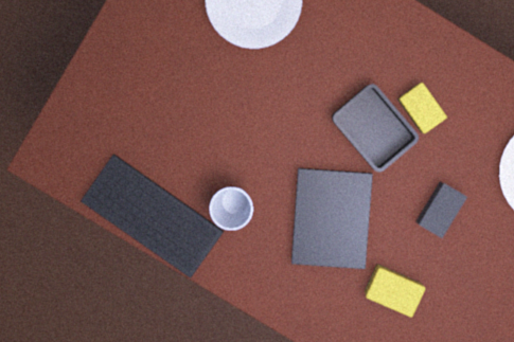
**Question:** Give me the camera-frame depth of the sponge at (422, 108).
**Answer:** 1.4 metres

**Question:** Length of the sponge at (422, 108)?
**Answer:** 0.1 metres

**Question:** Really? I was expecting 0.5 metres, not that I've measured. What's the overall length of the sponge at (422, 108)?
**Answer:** 0.1 metres

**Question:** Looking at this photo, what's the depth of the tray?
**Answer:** 1.4 metres

